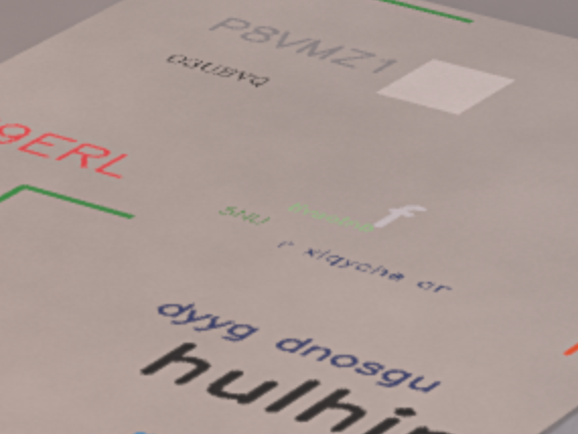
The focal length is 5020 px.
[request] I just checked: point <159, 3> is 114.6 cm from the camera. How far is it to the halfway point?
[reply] 57.3 cm
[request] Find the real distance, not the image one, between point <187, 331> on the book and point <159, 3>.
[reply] Around 17.7 cm
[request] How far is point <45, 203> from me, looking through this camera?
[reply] Around 104 cm
